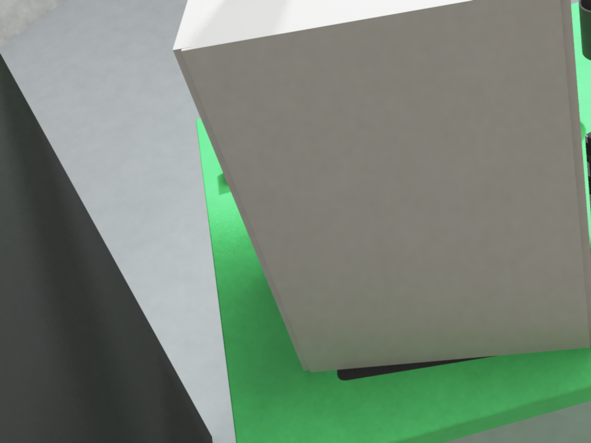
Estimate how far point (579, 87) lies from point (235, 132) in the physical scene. Close to 28.8 inches.
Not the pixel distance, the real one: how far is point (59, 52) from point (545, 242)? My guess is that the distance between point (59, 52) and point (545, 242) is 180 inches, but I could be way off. It's about 121.8 inches.
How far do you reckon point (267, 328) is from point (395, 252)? They're about 11.8 inches apart.
